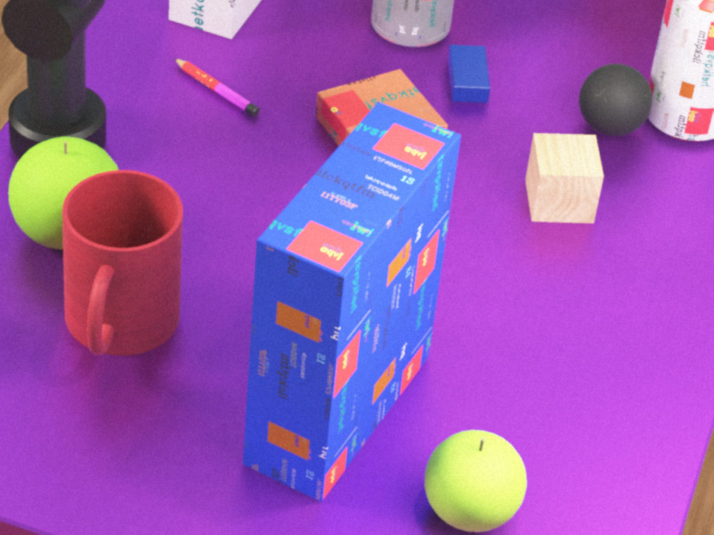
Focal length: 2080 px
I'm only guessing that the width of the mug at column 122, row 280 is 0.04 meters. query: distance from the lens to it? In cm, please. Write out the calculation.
Actual size ≈ 7.9 cm
Opposite edges: (63, 263), (180, 263)
Apparent size = 180 - 63 = 117 px
Depth = focal length · actual size / apparent size = 2080 · 7.9 / 117 = 140.4 cm
